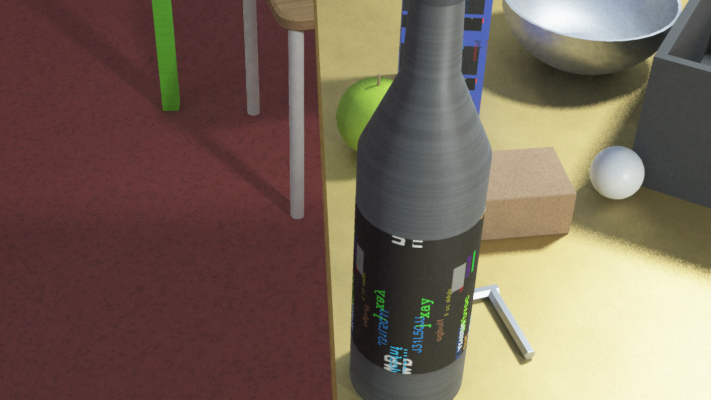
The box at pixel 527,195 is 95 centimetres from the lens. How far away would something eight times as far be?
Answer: 760 centimetres.
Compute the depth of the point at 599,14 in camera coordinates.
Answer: Approximately 126.4 centimetres.
